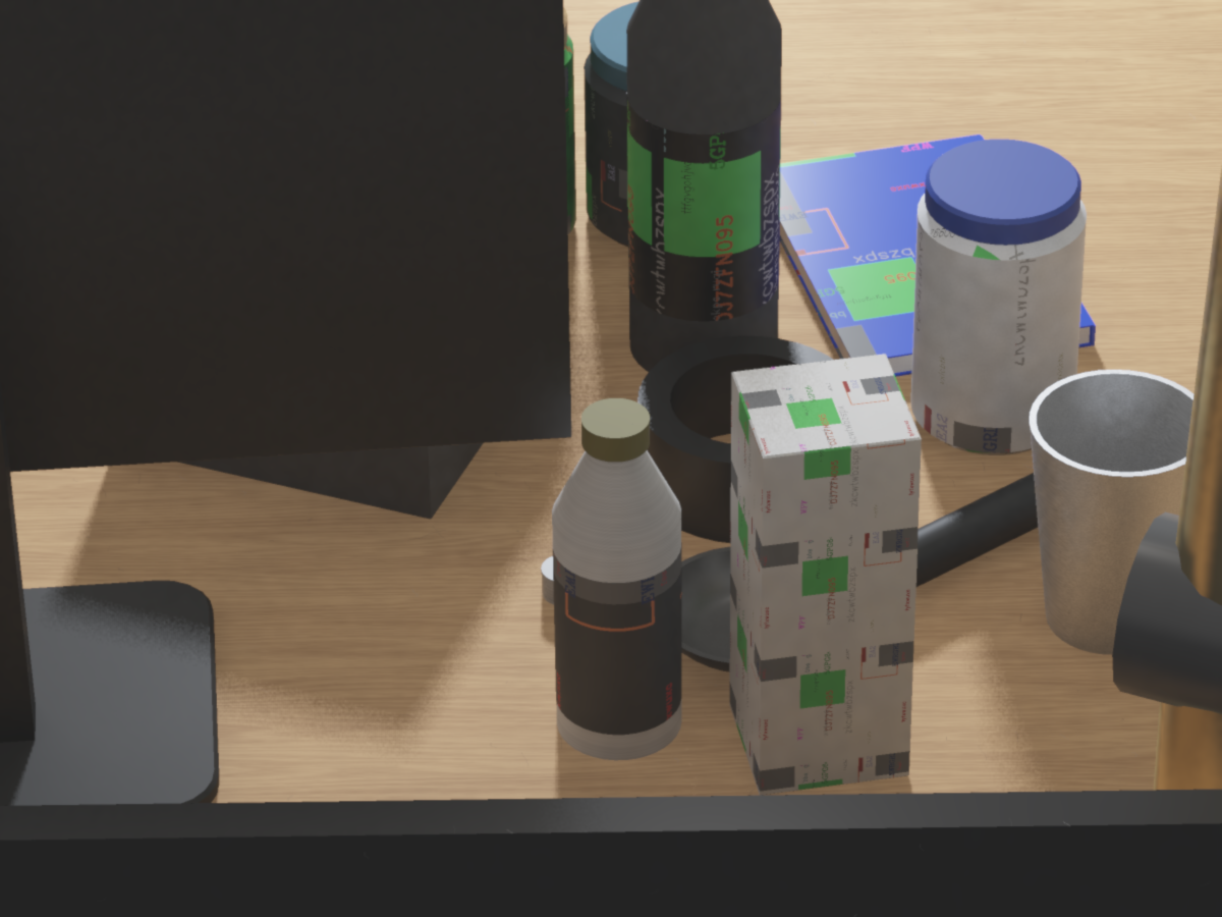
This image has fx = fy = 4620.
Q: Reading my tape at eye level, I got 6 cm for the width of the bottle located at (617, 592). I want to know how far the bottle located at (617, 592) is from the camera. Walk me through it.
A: Actual size ≈ 6.0 cm (from the question)
Endpoints: (553, 579), (681, 578)
Size in the image = √((681 − 553)² + (579 − 578)²) = 128 px
Depth = focal length × actual size / size in the image = 4620 × 6.0 / 128 = 216.6 cm
